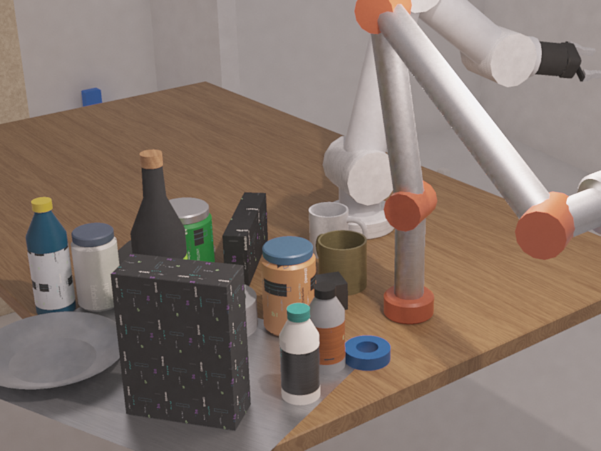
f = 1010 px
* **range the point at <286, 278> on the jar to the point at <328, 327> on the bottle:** 12 cm
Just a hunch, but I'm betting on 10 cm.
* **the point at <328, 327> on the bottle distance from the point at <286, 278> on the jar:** 12 cm
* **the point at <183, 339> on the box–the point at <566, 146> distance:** 378 cm
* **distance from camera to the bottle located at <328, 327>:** 138 cm
